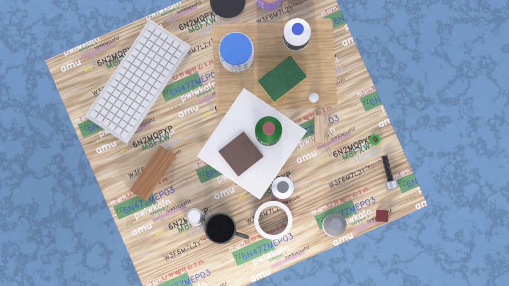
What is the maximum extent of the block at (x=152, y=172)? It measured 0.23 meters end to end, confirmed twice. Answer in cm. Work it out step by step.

Actual span = 23.0 cm (given)
So the length is 23.0 cm.
